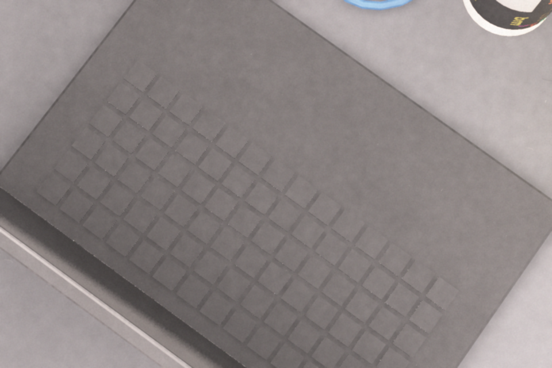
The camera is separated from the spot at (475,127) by 86.9 cm.
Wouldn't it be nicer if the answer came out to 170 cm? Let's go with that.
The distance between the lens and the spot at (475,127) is 86.9 cm.
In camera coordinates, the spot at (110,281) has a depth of 75.1 cm.
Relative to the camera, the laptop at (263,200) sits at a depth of 84.1 cm.
